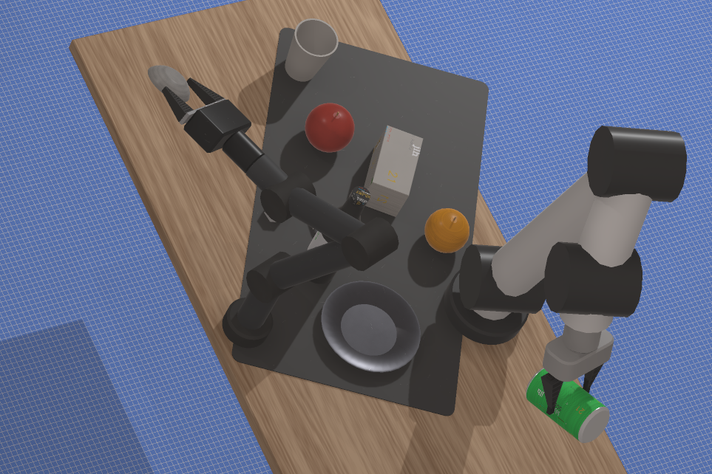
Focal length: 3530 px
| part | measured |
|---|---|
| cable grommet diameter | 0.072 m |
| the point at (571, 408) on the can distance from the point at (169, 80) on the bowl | 0.79 m |
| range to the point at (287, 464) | 5.49 m |
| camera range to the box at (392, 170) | 5.75 m |
